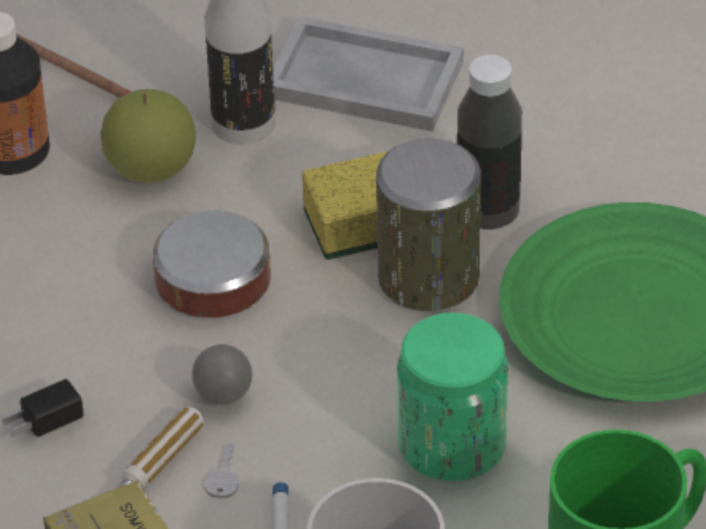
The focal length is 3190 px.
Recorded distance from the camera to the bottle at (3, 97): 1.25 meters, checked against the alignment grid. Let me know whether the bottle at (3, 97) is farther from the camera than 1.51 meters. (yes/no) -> No
